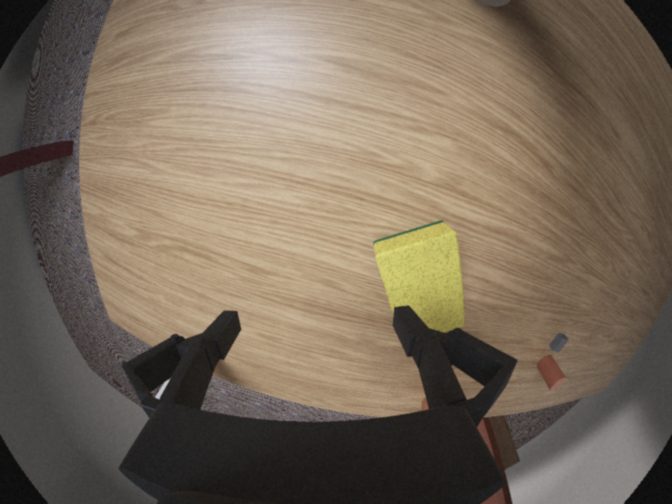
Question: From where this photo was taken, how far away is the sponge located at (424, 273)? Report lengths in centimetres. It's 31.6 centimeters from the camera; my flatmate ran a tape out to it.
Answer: 31.6 centimeters

